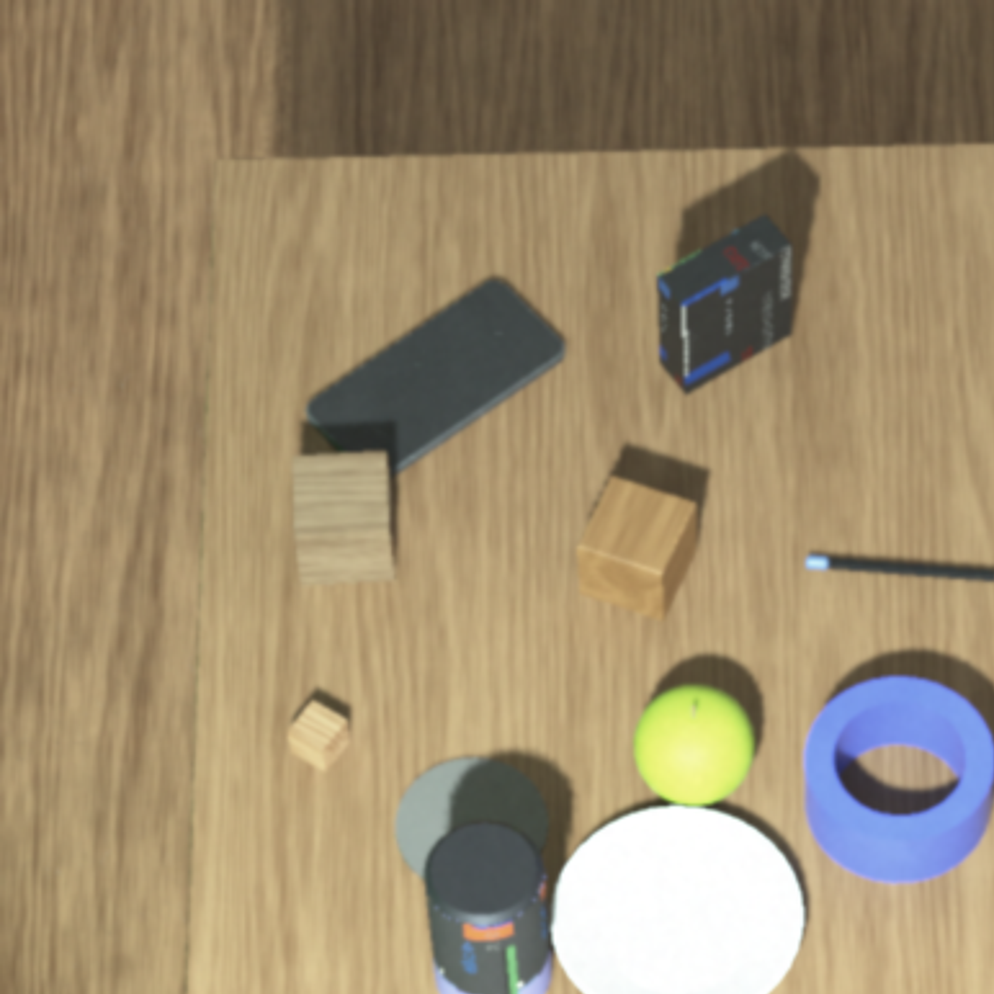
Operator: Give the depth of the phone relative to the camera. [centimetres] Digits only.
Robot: 336
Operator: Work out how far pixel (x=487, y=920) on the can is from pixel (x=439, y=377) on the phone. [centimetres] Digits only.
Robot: 45
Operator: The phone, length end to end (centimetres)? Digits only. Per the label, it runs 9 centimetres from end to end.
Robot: 9
